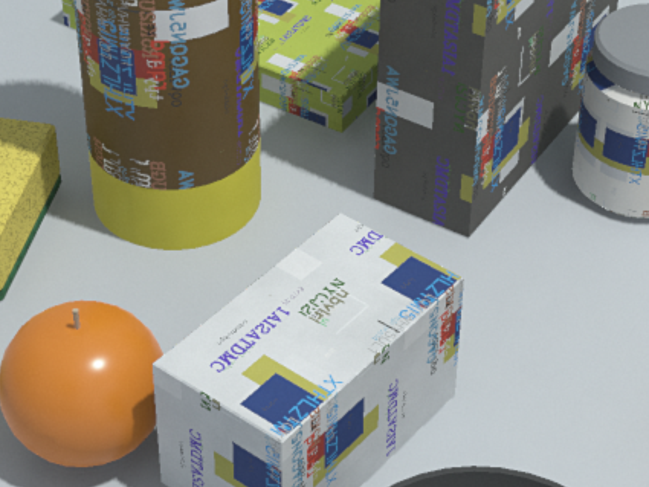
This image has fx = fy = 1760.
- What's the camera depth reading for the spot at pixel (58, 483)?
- 78.3 cm.
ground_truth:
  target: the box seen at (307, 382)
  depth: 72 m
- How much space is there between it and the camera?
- It looks closer to 72.5 cm, so I'd double-check that 72 m.
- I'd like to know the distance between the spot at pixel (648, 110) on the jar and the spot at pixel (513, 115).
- 7.1 cm.
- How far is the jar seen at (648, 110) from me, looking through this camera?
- 86.6 cm.
